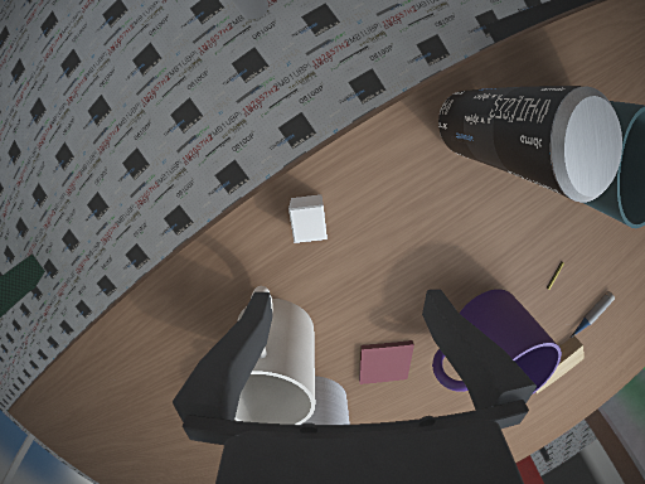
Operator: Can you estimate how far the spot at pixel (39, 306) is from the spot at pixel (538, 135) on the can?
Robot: 196.9 centimeters
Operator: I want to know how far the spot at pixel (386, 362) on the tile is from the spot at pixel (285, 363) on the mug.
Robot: 14 centimeters
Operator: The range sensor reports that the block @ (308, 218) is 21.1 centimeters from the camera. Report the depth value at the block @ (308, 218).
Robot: 21.1 centimeters
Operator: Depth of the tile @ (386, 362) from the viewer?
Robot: 30 centimeters
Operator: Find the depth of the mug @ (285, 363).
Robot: 20.2 centimeters
